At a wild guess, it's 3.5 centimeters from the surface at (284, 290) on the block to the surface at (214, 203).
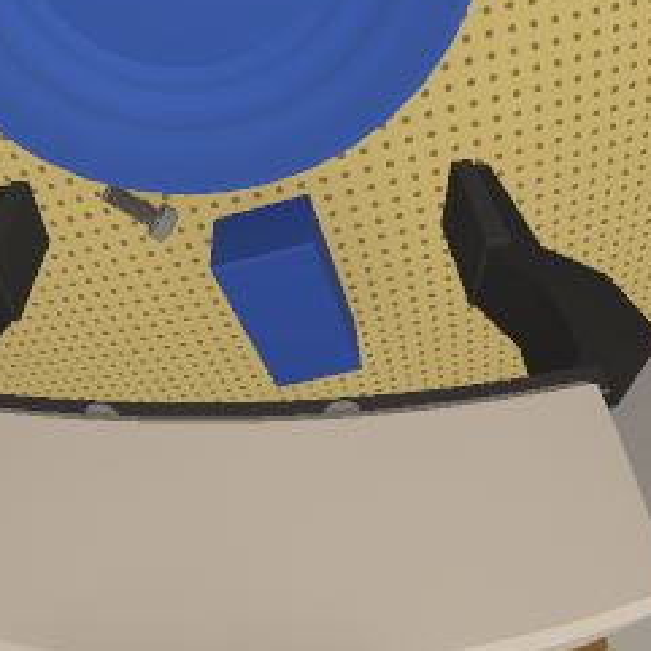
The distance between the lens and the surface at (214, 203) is 20.4 centimeters.
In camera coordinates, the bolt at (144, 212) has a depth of 19.3 centimeters.
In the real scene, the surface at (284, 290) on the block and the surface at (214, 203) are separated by 4.1 centimeters, point to point.
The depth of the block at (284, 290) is 20 centimeters.
